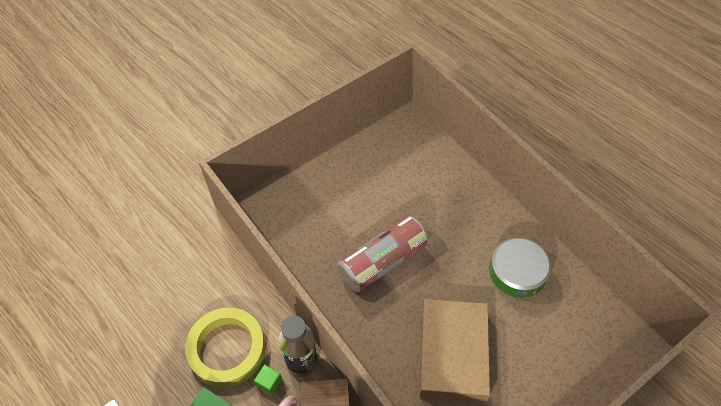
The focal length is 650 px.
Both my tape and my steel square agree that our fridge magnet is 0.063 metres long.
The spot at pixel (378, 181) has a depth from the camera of 1.066 metres.
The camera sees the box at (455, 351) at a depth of 0.878 metres.
